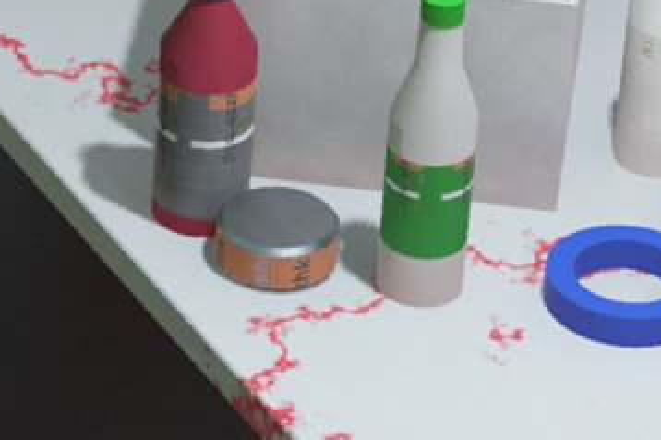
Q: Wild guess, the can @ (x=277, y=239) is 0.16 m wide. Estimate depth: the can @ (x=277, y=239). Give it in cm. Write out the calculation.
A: Actual size ≈ 8.3 cm
Edges: (216, 238), (338, 238)
Size in pixels = 338 − 216 = 122 px
Focal length ≈ 5210 px
Distance from the camera = focal length × actual size / size in pixels = 5210 × 8.3 / 122 = 354.5 cm
